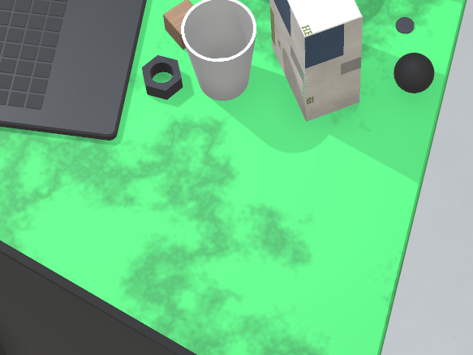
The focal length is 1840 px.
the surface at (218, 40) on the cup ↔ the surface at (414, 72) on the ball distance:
0.21 m
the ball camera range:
1.91 m
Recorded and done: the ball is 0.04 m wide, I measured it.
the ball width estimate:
0.04 m
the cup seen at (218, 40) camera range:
1.83 m
